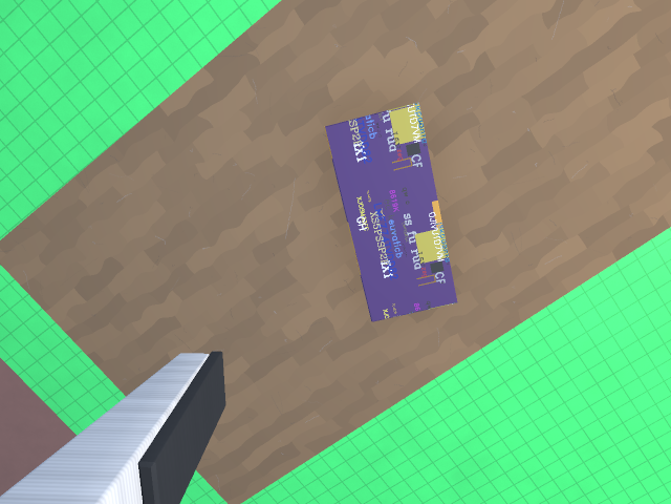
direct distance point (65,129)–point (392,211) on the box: 265mm
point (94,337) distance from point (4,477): 1633mm
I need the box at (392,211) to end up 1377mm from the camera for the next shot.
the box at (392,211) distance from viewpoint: 325mm
